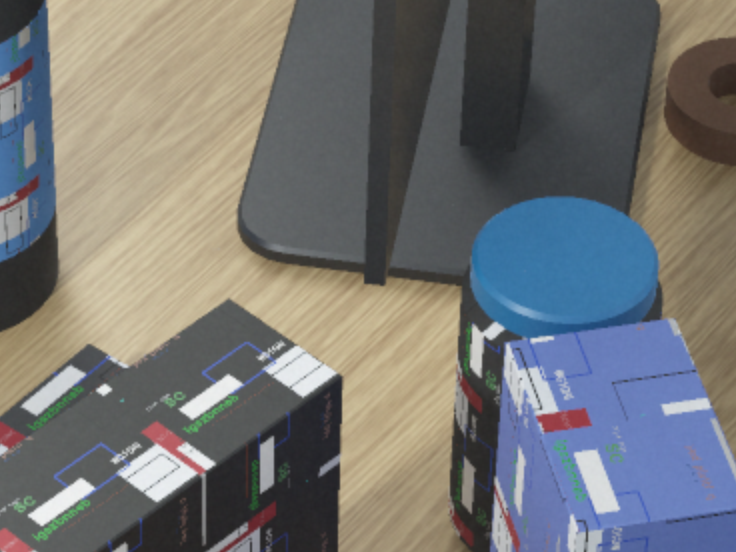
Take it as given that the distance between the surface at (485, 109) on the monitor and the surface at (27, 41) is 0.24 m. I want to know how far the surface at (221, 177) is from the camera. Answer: 1.58 m.
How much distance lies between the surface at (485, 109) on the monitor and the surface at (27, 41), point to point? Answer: 0.24 m.
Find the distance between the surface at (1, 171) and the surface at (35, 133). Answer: 0.02 m.
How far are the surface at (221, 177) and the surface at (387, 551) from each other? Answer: 0.23 m.
